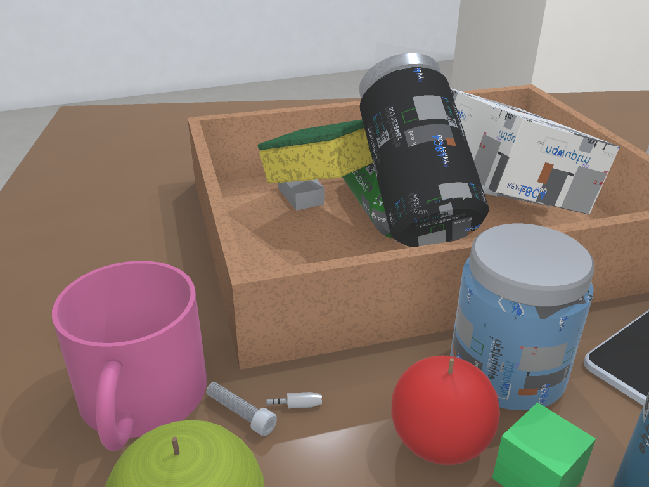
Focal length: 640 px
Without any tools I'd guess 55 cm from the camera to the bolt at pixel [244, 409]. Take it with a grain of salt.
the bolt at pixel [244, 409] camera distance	41 cm
